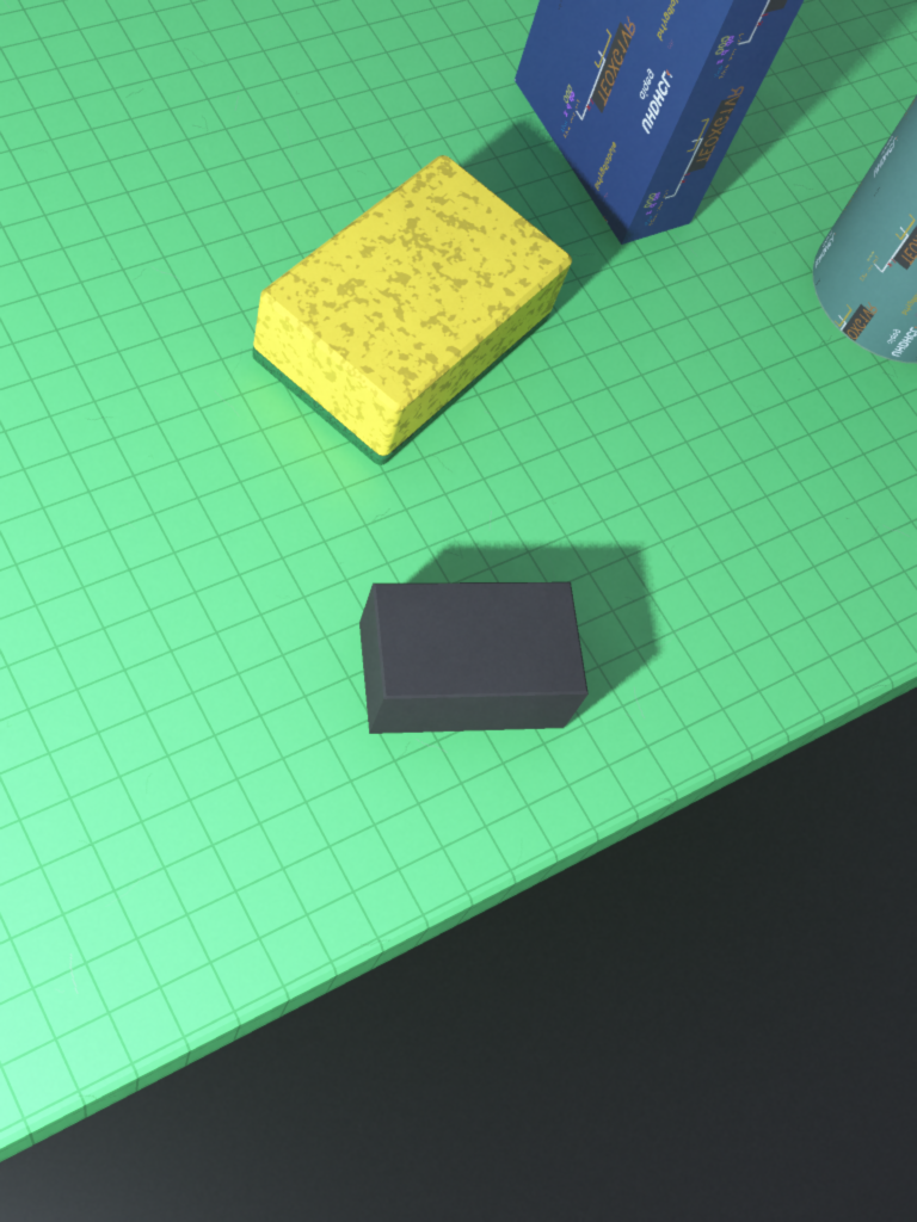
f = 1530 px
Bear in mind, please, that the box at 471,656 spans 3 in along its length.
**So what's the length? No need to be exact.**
It's 3 in long.

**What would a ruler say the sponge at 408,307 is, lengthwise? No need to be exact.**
It's 4 in long.

